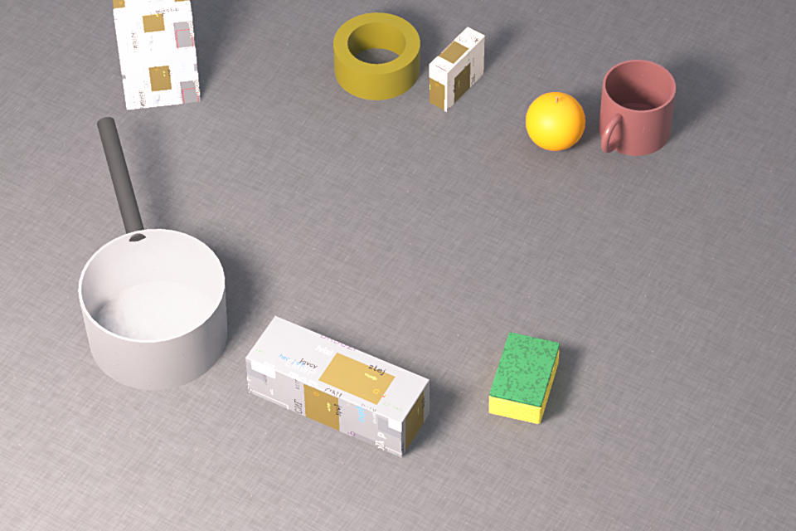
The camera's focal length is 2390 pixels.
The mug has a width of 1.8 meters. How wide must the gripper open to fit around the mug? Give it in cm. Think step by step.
1.8 meters can't be right, so I'll go by the picture.
Depth ~ 299.7 cm
Endpoints: (601, 103), (673, 111)
Apparent span = sqrt((673 - 601)**2 + (111 - 103)**2) = 72 px
True span = depth * apparent span / focal length = 299.7 * 72 / 2390 = 9.0 cm
